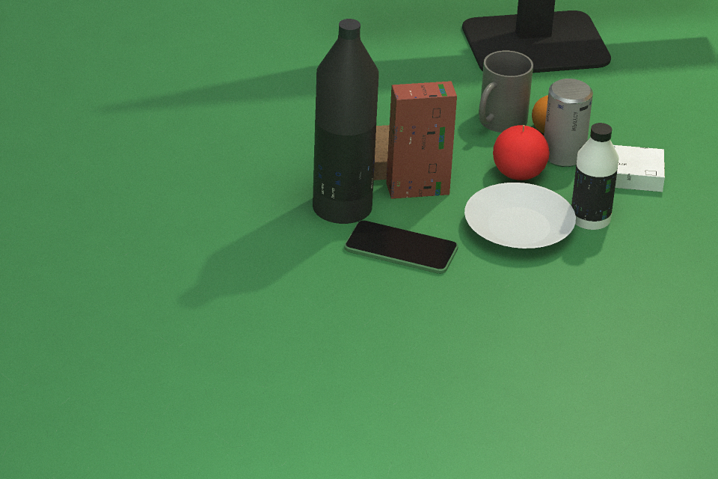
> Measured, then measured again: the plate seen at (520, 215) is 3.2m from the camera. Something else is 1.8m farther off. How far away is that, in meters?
5
